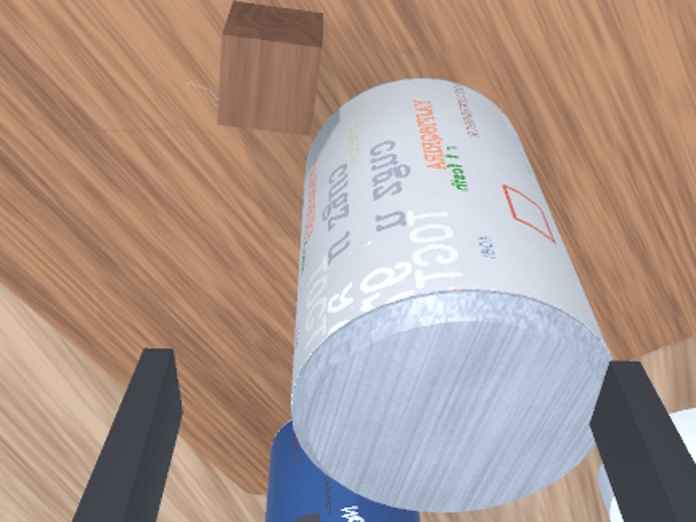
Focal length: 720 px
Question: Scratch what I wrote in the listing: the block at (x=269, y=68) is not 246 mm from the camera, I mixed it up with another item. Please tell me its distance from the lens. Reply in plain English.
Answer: It's about 197 mm away.

